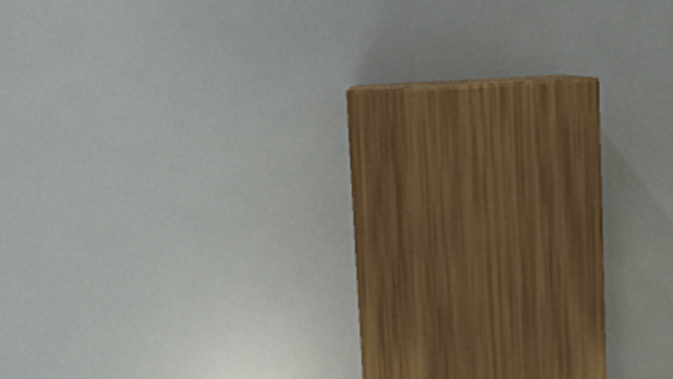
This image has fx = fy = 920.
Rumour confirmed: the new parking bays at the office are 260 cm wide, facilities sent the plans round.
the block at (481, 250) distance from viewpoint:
14.3 cm
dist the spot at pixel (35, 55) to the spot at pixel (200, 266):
5 cm
